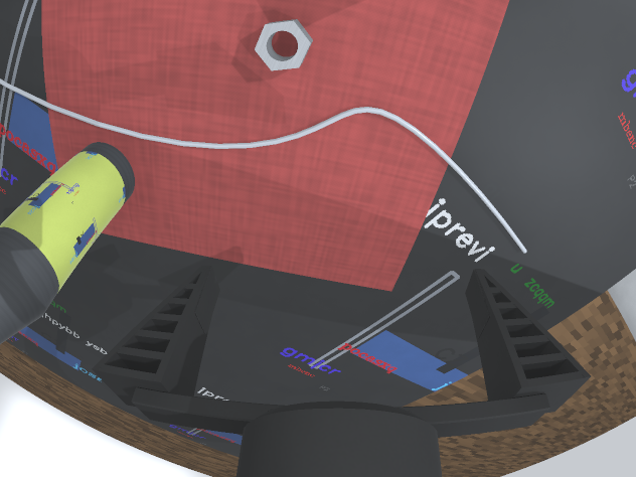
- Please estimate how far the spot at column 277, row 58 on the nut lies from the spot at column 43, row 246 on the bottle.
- Around 15.9 centimetres, point to point.
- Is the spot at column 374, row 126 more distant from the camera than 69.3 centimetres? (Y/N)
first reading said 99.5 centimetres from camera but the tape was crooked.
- N
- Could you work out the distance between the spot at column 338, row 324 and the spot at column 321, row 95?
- roughly 20.5 centimetres
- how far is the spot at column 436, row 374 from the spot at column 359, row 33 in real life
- About 35 centimetres.
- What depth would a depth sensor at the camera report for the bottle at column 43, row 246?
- The bottle at column 43, row 246 sits about 15.1 centimetres away.
